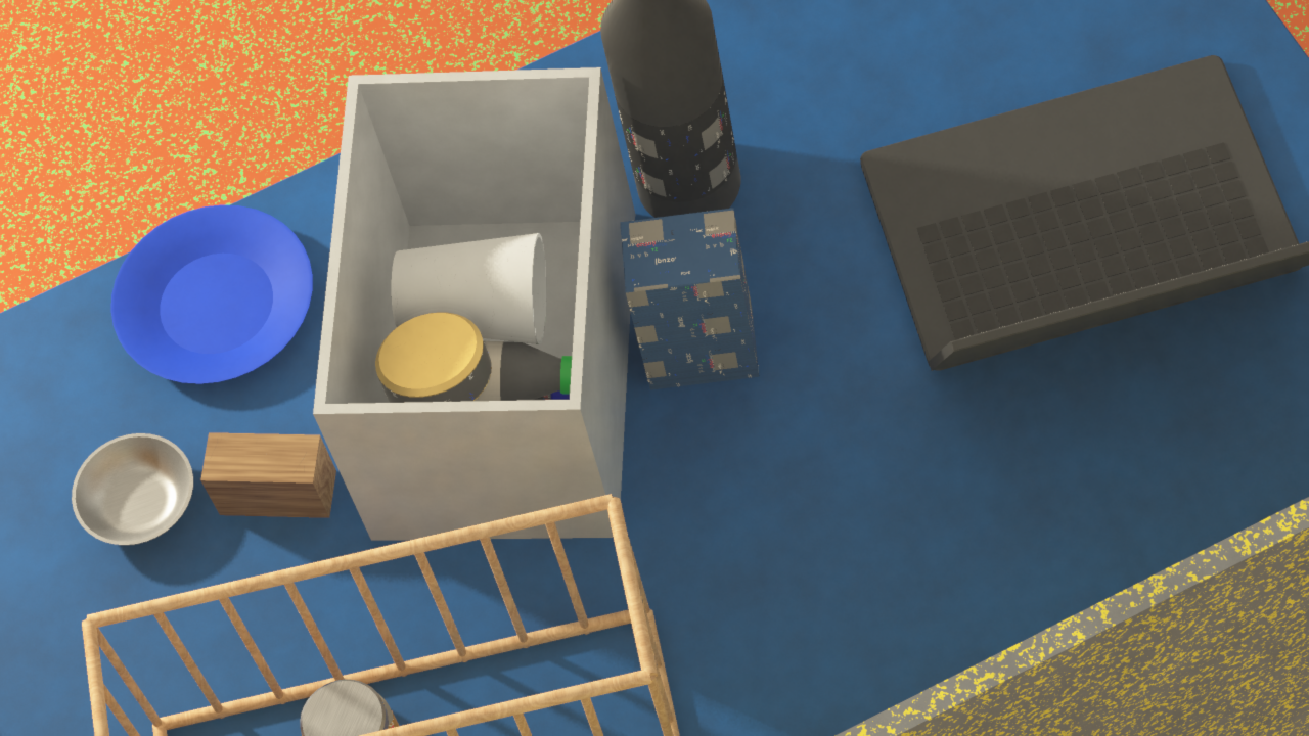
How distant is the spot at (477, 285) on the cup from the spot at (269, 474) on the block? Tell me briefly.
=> Around 23 centimetres, point to point.
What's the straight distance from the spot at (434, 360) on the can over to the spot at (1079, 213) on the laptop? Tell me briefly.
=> It comes to 56 centimetres.
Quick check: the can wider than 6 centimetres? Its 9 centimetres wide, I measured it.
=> Yep.
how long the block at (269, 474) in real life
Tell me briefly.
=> 11 centimetres.
